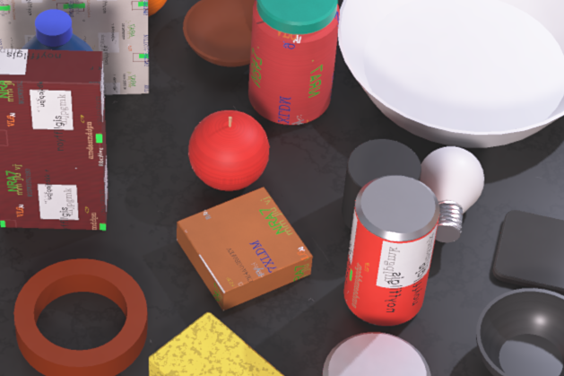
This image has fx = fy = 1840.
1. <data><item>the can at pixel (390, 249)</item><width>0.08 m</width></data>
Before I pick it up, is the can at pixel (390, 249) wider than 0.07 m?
Yes
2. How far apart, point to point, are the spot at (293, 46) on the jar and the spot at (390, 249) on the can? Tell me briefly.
Straight line: 0.28 m.
